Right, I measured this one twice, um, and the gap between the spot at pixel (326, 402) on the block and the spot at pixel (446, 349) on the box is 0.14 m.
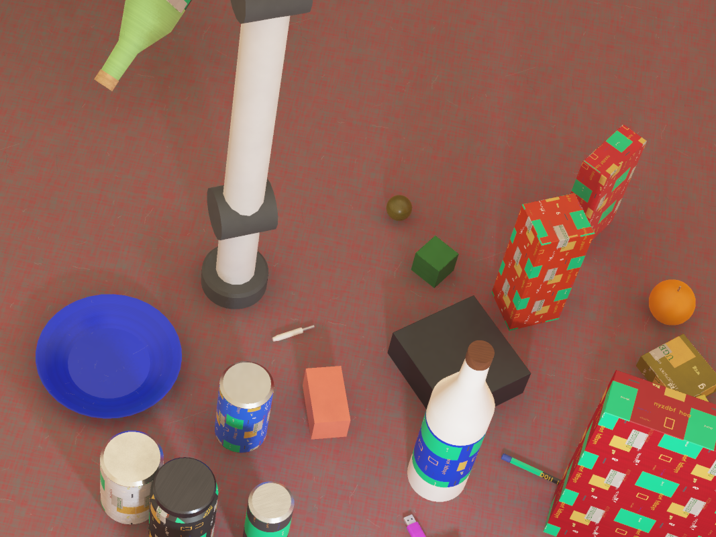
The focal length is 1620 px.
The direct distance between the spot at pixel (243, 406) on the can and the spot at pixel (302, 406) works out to 0.13 m.
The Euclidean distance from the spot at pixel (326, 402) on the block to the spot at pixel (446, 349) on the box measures 0.14 m.
